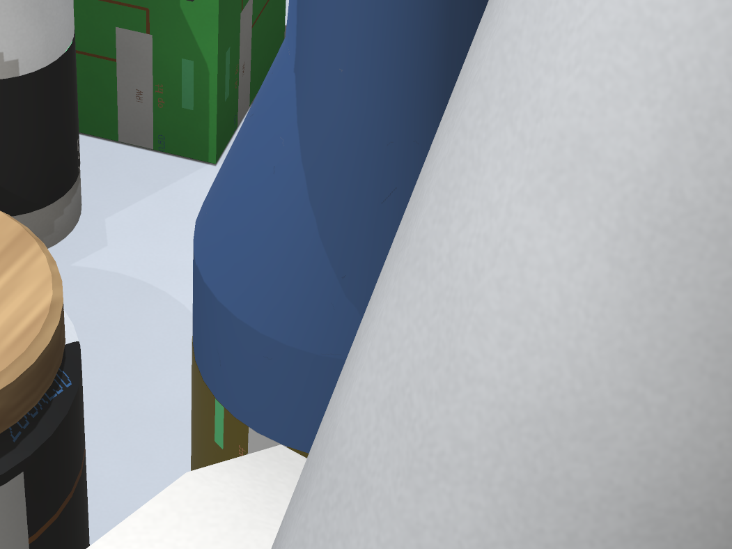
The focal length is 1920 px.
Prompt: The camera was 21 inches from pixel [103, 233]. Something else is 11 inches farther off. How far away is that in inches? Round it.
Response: 32 inches

